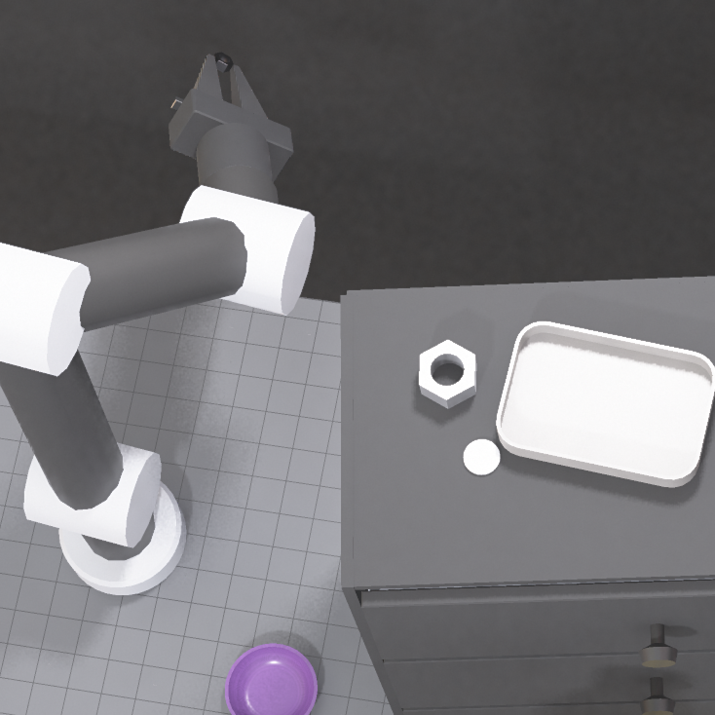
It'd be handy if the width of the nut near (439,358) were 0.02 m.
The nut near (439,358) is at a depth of 1.89 m.
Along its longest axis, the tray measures 0.14 m.
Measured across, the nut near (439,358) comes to 0.04 m.
